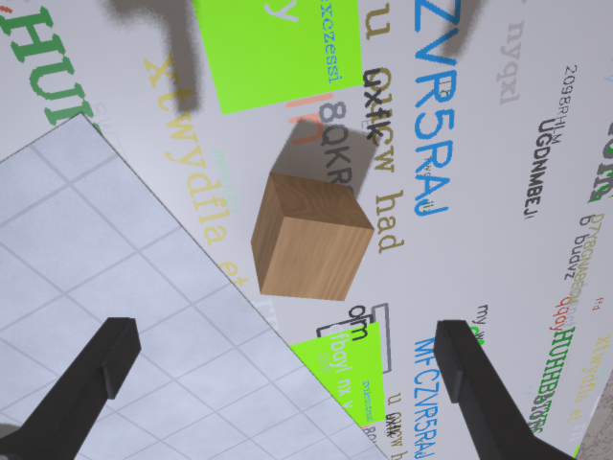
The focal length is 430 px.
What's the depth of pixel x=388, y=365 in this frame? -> About 11 in
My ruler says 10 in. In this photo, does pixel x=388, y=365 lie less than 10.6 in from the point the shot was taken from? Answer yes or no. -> Yes
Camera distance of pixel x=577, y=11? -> About 6.3 in
